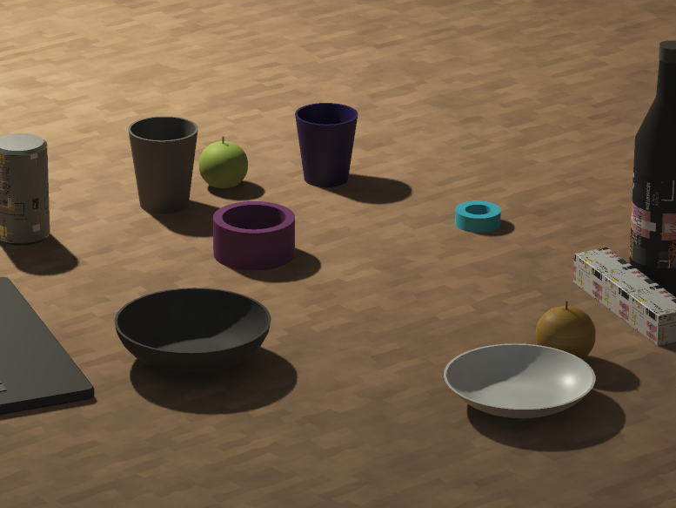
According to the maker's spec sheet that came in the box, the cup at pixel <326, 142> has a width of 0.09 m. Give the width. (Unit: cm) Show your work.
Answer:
True size ≈ 9.0 cm (from the question)
Answer: 9.0 cm
